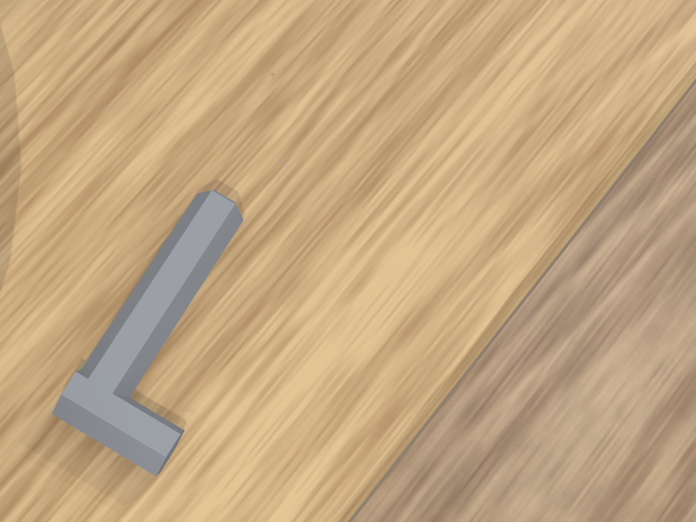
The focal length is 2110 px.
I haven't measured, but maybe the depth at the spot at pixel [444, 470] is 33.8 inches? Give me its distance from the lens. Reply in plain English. Its depth is about 52.6 inches.
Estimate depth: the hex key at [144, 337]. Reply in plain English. It's about 13.7 inches away.
